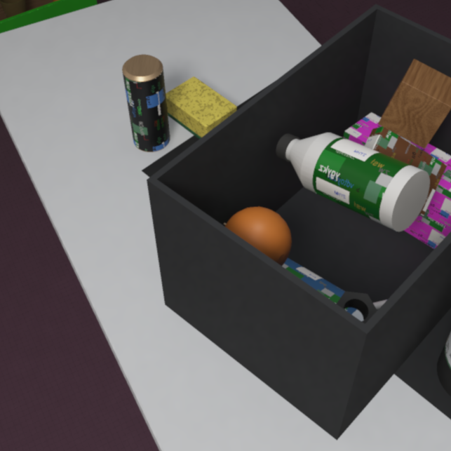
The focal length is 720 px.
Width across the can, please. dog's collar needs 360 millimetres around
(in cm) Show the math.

Distance from the camera ≈ 96.5 cm
Opposite edges: (128, 105), (165, 101)
Apparent size = √((165 − 128)² + (105 − 101)²) = 37 px
Real size = distance from the camera × apparent size ÷ focal length = 96.5 × 37 ÷ 720 = 5.0 cm
